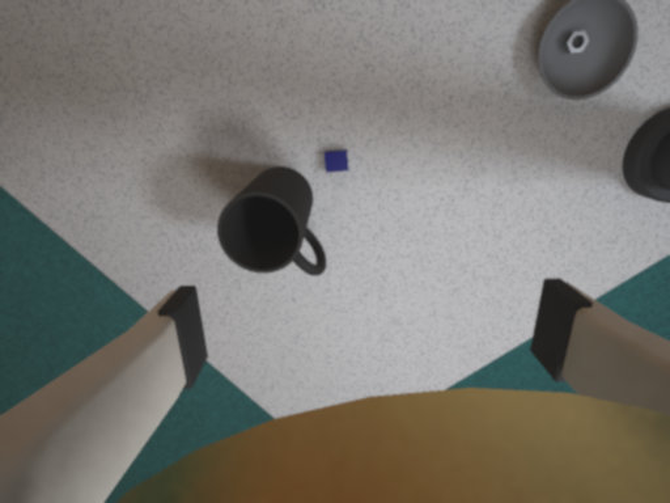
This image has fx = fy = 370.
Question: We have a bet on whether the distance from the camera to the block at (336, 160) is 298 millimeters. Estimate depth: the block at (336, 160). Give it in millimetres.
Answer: roughly 365 millimeters

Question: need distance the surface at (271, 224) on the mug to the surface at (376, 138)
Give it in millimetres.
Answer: roughly 139 millimeters

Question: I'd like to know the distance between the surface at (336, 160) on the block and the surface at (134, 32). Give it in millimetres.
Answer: roughly 213 millimeters

